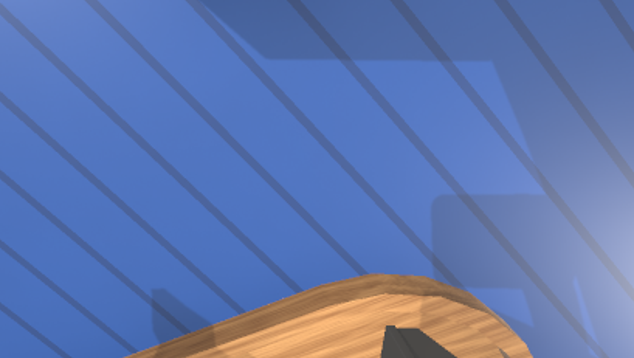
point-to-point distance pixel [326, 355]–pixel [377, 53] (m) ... 0.109
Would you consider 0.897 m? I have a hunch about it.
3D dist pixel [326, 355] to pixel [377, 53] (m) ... 0.109
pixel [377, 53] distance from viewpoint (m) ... 0.169
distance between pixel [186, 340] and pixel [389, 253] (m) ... 0.08
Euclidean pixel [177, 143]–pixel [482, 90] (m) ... 0.097
